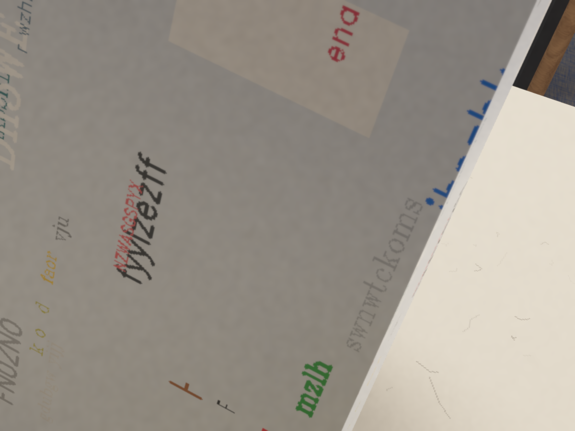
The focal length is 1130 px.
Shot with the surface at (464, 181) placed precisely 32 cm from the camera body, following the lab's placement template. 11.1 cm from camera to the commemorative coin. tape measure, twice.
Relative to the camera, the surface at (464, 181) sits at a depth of 32 cm.
